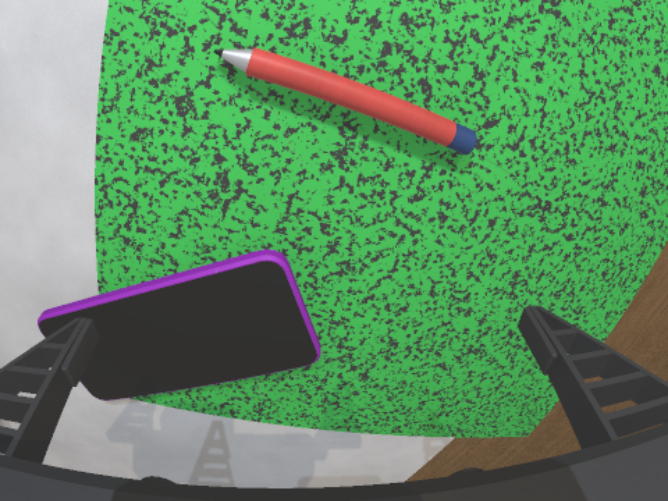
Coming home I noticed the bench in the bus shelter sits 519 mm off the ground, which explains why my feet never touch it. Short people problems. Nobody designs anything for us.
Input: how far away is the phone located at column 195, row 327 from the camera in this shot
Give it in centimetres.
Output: 20
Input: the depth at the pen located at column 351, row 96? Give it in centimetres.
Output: 14.7
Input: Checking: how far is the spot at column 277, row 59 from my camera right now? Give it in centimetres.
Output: 13.9
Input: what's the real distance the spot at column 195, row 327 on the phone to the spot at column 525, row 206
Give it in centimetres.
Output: 17.1
